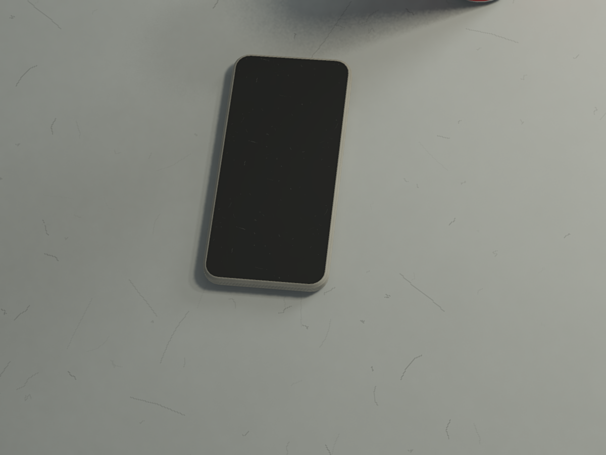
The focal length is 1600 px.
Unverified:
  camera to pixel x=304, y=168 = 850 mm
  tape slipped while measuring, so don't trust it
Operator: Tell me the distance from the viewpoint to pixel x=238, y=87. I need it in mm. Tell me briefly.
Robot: Estimated at 948 mm.
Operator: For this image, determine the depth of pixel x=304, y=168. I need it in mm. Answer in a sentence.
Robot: It's roughly 922 mm from the lens.
